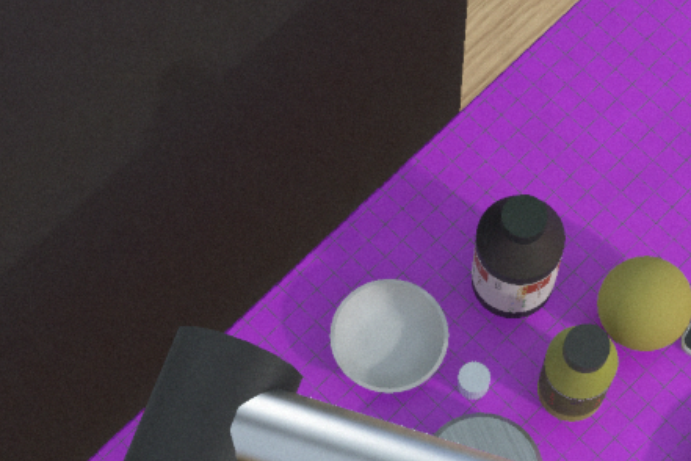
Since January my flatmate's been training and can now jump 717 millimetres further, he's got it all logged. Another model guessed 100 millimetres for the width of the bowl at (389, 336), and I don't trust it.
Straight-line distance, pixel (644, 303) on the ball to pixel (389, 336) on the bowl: 185 millimetres.
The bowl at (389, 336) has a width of 82 millimetres.
